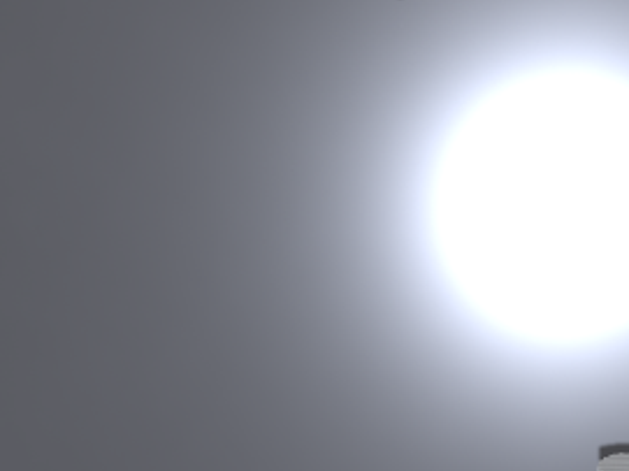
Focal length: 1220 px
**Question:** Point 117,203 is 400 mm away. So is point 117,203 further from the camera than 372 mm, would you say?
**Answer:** yes

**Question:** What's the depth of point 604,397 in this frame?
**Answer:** approximately 382 mm

